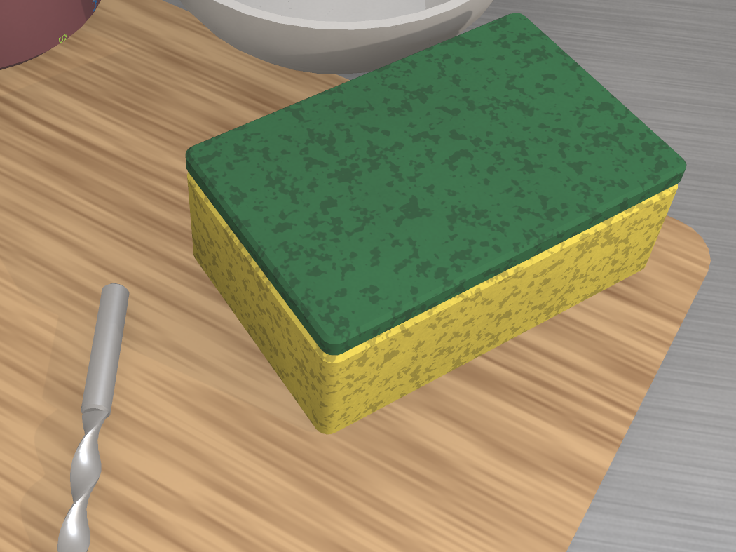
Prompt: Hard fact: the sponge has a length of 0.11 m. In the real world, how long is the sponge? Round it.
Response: 0.11 m

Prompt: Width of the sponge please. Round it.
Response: around 0.08 m

